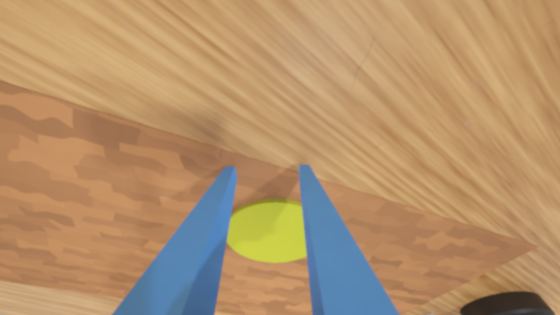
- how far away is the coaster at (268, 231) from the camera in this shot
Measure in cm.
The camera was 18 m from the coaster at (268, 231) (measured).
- 18 m can't be right. It looks like about 18.4cm.
